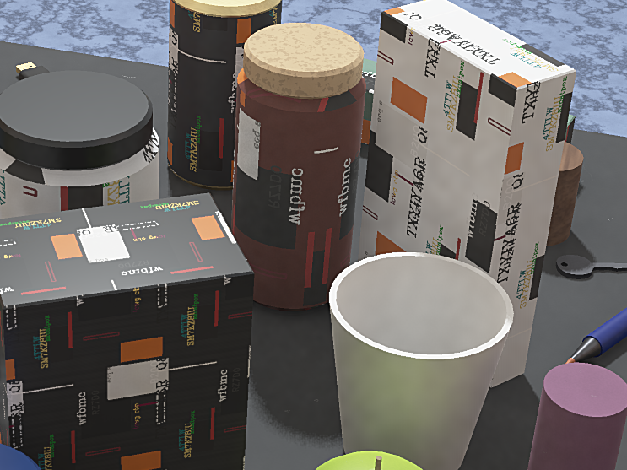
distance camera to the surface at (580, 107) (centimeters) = 308
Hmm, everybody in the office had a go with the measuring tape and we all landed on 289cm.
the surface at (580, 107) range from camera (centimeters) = 289
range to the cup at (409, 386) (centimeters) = 62.1
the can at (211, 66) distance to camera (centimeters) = 81.7
